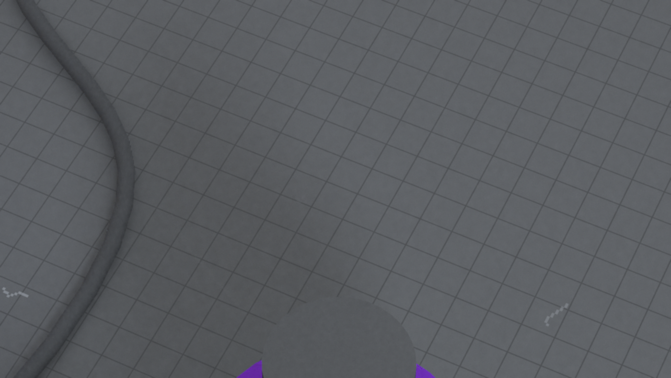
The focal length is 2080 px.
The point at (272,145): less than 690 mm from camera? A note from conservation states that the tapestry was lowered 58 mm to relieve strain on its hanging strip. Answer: yes
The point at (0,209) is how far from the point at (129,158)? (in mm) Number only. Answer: 39
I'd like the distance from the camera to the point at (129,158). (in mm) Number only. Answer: 588
